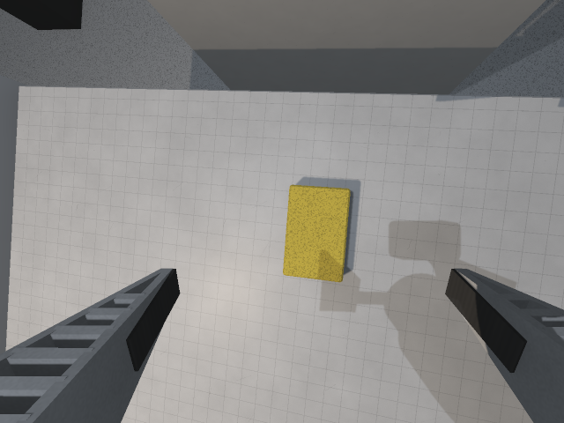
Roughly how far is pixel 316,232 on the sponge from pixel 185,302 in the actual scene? 219 millimetres.
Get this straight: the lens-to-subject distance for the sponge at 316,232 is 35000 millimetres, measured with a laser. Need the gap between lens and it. Roughly 336 millimetres. The 35000 millimetres figure must have the wrong number or unit.
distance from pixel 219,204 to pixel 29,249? 334 millimetres.
